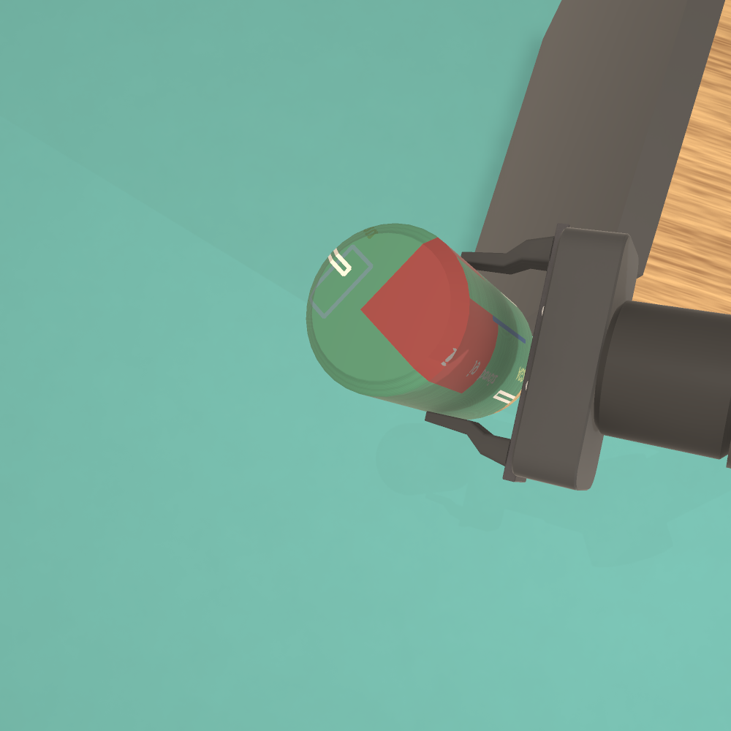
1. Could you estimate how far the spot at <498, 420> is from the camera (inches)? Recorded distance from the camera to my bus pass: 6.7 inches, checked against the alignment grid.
52.8 inches.
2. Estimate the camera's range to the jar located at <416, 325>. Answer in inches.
13 inches.
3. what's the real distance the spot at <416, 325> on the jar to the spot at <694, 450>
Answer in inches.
5 inches.
